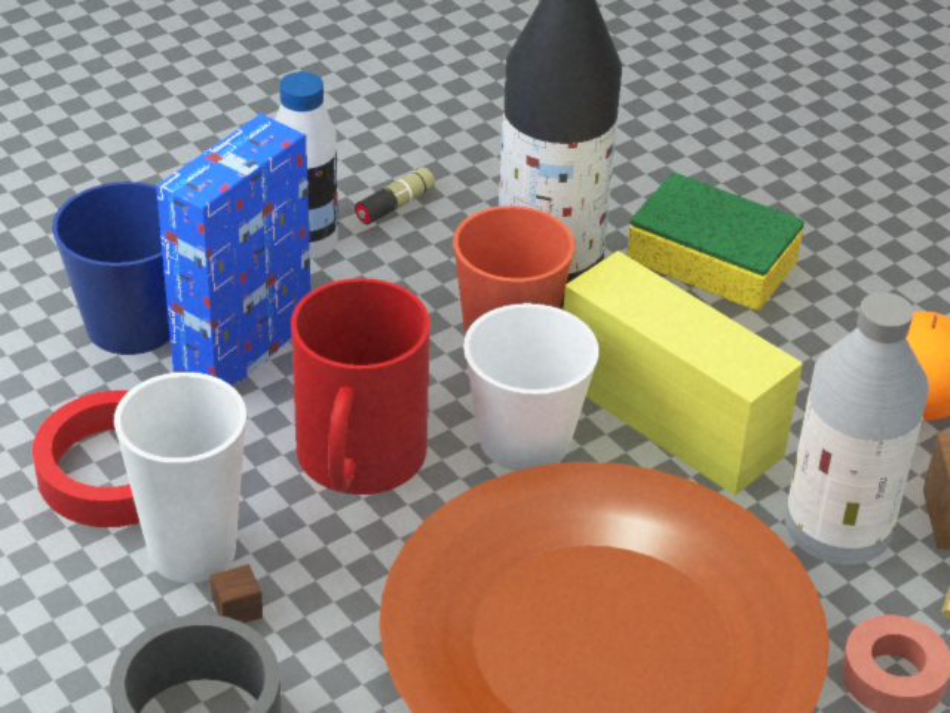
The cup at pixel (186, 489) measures 64 millimetres across.
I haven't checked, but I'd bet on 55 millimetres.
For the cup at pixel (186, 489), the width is 64 millimetres.
